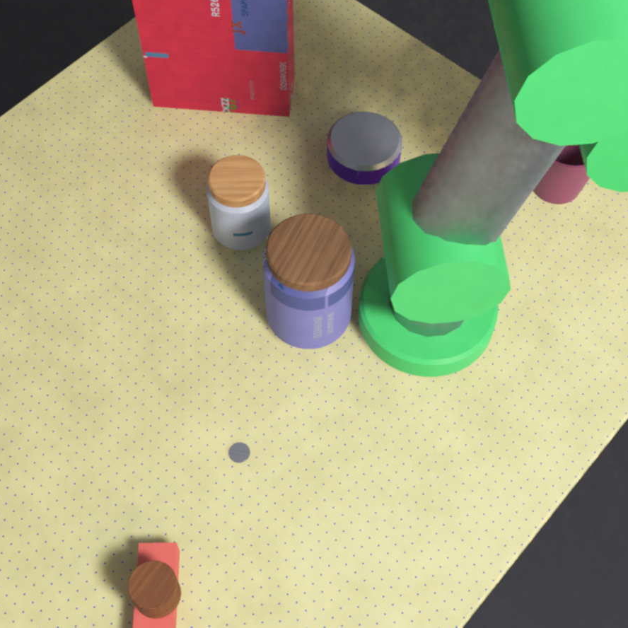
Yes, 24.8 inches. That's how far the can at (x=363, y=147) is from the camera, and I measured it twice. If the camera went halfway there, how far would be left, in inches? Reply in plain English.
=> That comes to 12.4 inches.
